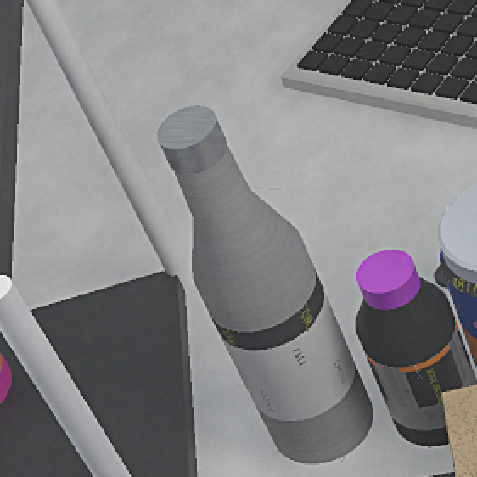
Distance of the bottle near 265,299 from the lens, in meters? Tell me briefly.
Looks like 0.806 m.
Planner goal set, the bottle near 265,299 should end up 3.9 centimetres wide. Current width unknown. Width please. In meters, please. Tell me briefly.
0.058 m
